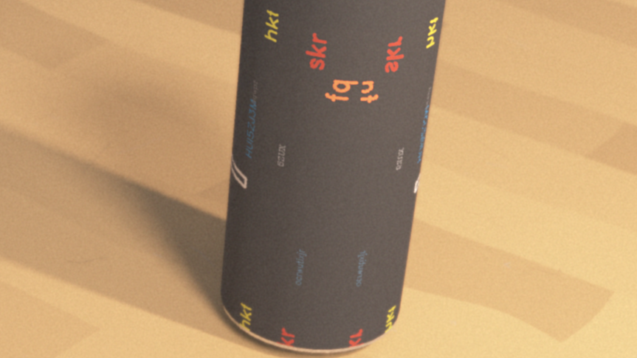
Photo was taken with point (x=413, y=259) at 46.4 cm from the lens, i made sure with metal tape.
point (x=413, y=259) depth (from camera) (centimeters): 46.4
